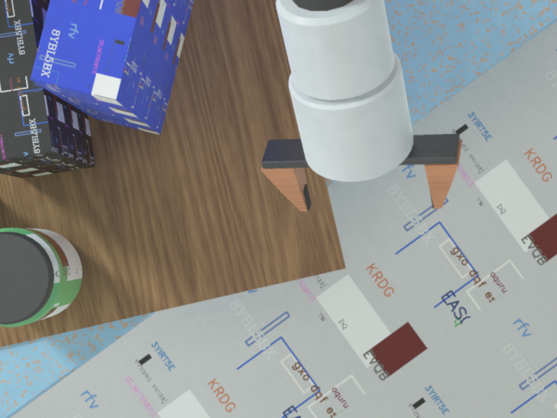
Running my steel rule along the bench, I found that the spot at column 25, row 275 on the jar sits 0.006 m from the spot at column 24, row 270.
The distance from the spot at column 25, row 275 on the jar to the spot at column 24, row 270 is 0.006 m.
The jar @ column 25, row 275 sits 1.427 m from the camera.
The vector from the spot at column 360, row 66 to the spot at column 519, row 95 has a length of 1.765 m.
